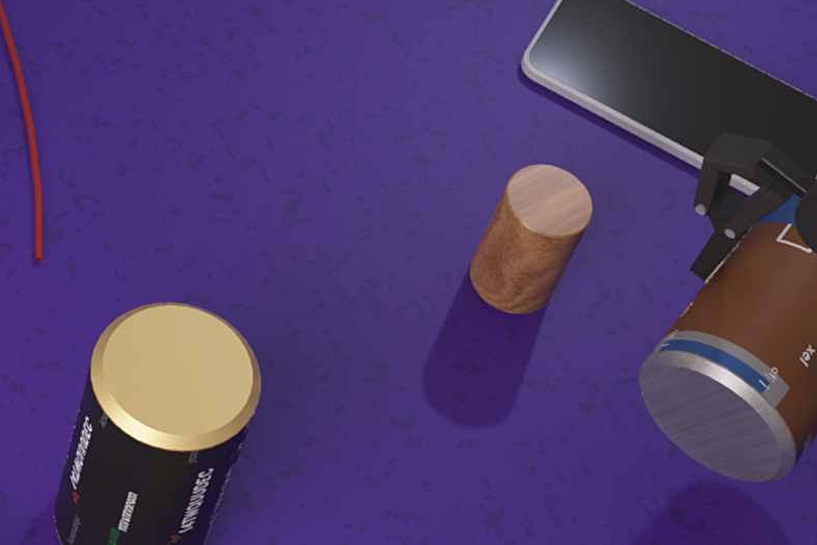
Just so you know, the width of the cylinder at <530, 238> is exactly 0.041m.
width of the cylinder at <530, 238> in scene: 0.041m
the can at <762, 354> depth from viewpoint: 0.976m
